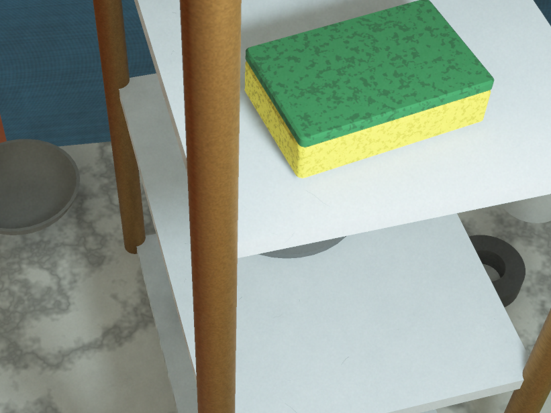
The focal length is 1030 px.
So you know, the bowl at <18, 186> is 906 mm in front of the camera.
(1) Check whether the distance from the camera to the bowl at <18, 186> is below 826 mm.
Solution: no
